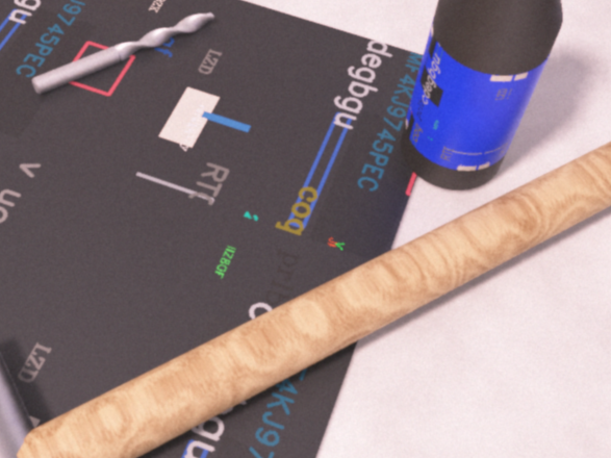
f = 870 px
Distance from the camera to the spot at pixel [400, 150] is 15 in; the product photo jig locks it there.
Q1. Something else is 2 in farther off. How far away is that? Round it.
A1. Going by the figure you gave, it's 17 in.

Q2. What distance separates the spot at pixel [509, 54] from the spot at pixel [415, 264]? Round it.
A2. 3 in

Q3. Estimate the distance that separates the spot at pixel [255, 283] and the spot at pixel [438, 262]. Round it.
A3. 3 in

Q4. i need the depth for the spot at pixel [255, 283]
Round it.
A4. The camera is 13 in from the spot at pixel [255, 283].

